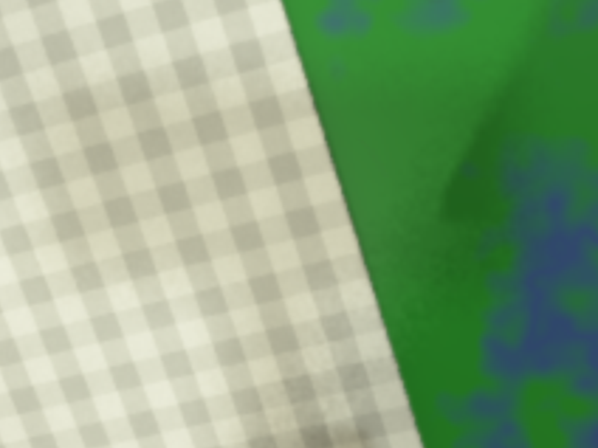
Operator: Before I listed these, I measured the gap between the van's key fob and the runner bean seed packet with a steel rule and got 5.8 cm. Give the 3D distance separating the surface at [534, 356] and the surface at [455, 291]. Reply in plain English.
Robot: Approximately 1.9 cm.
